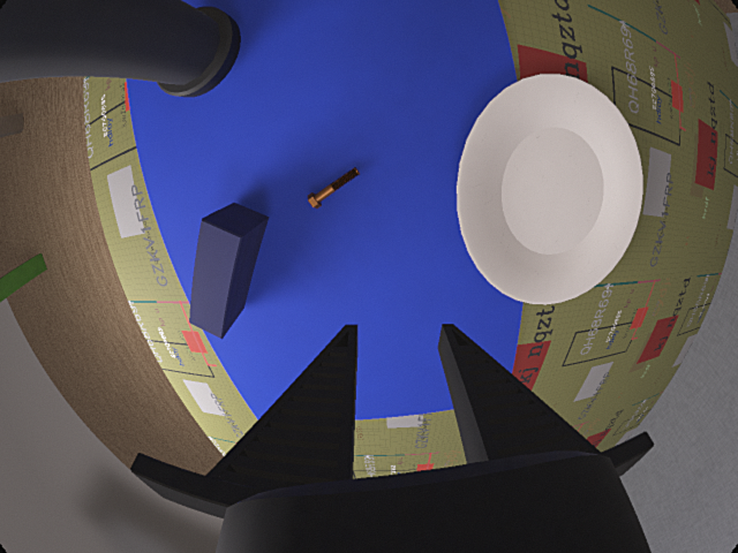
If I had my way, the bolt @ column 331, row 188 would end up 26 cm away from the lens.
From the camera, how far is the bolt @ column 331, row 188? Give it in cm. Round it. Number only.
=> 22
